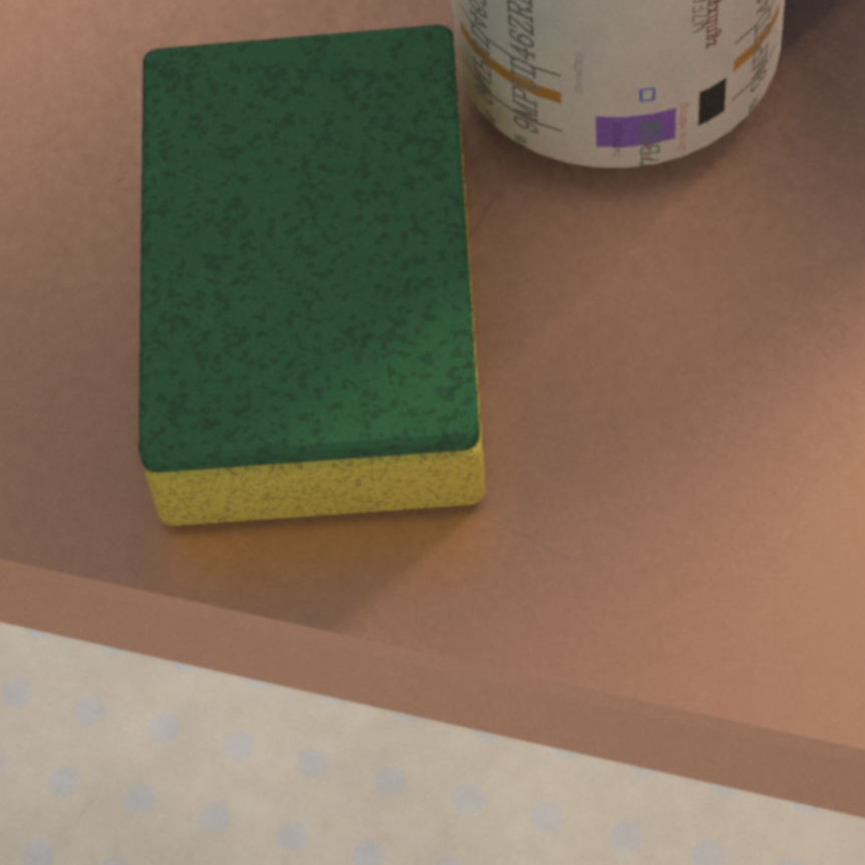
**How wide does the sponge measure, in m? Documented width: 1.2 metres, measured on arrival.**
It looks closer to 0.07 metres, so I'd double-check that 1.2 metres.

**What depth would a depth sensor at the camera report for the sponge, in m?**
I'd estimate 0.52 metres.

